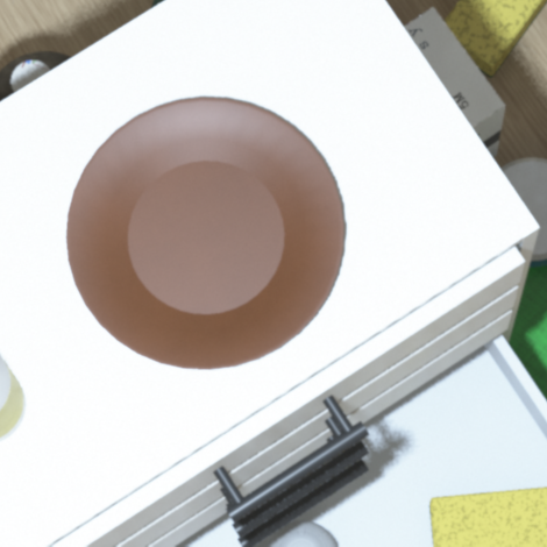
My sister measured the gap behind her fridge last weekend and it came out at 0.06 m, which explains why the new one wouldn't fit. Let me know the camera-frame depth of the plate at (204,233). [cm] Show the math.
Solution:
True size ≈ 17.9 cm
Edges: (107, 331), (302, 136)
Size in the image = √((302 − 107)² + (331 − 136)²) = 276 px
Focal length ≈ 2930 px
Distance = focal length × true size / size in the image = 2930 × 17.9 / 276 = 190.0 cm
